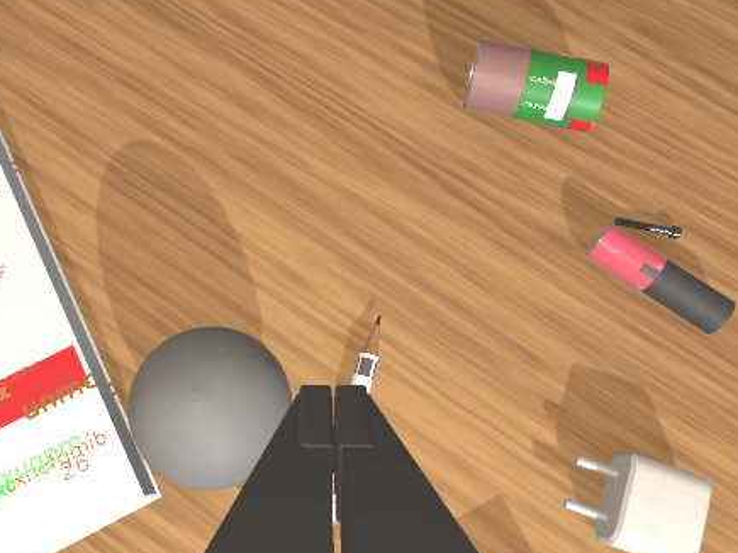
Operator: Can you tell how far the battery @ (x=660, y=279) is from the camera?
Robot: Approx. 31.1cm
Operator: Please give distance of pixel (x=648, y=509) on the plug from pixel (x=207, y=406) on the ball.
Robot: Approx. 18.2cm
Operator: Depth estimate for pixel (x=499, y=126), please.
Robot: Approx. 34.9cm
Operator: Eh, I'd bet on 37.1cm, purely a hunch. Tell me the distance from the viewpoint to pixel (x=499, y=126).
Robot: Approx. 34.9cm
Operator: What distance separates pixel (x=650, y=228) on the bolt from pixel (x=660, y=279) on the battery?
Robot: Approx. 3.2cm
